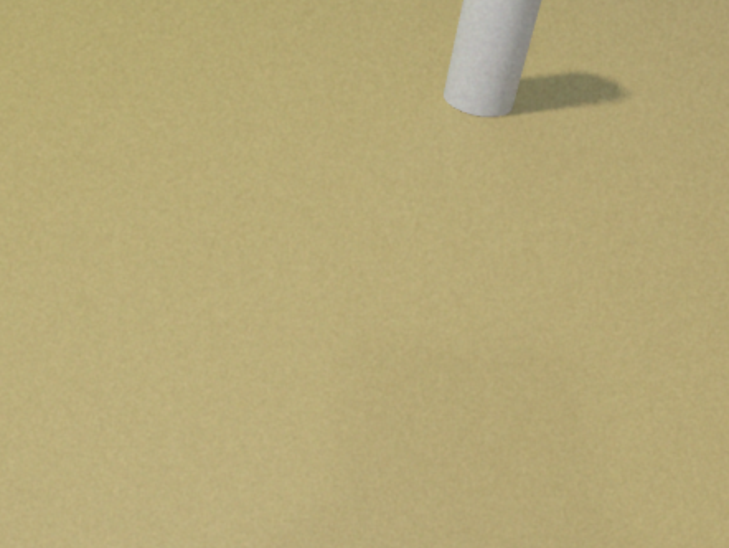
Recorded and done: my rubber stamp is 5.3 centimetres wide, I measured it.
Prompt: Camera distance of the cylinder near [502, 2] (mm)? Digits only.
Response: 225

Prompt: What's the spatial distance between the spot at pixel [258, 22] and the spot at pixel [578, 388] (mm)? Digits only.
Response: 187

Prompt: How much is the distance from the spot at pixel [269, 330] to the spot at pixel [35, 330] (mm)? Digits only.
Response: 43

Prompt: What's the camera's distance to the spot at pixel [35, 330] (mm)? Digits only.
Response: 147

